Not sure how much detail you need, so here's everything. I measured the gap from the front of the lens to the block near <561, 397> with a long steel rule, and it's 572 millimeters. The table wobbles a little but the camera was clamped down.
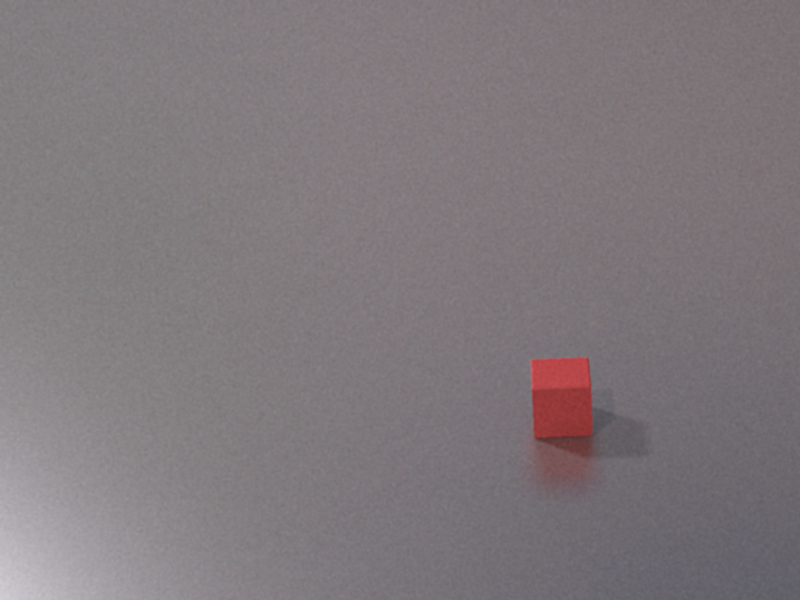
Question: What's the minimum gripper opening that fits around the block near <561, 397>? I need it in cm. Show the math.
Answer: Depth = 57.2 cm (your figure)
Edge pixels: (532, 398), (591, 396)
Apparent size = √((591 − 532)² + (398 − 396)²) = 59 px
Focal length ≈ 1830 px
Physical size = depth × apparent size / focal length = 57.2 × 59 / 1830 = 1.8 cm
